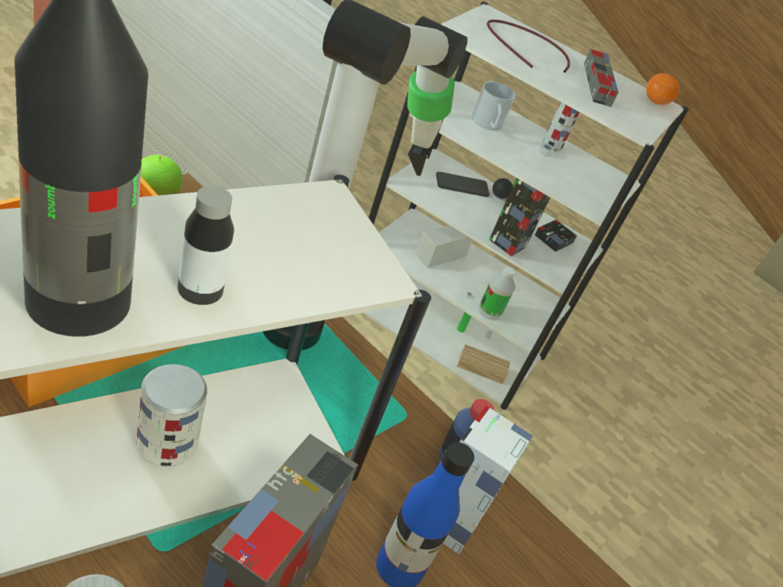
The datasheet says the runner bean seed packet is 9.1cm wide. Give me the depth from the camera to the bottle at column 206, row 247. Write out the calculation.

Physical size ~ 4.2 cm
Edges: (183, 242), (230, 248)
Apparent size = sqrt((230 - 183)**2 + (248 - 242)**2) = 47 px
Focal length ~ 820 px
Depth = focal length * physical size / apparent size = 820 * 4.2 / 47 = 73.3 cm
